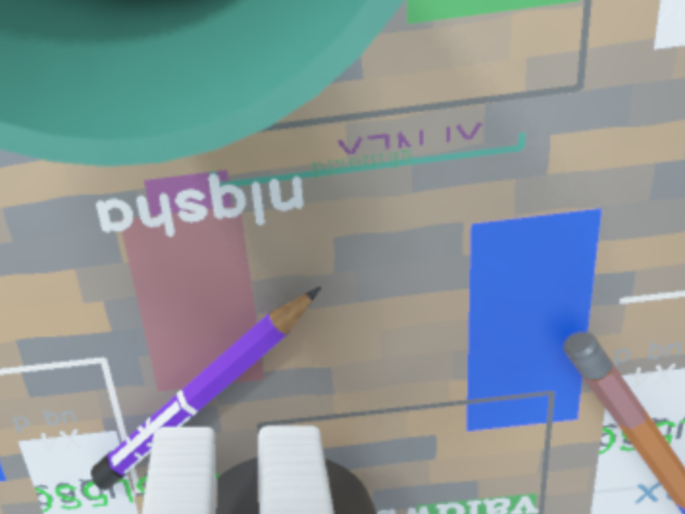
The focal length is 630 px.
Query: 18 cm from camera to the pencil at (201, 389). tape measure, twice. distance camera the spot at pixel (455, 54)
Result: roughly 15.3 cm
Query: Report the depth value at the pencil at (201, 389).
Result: 18 cm
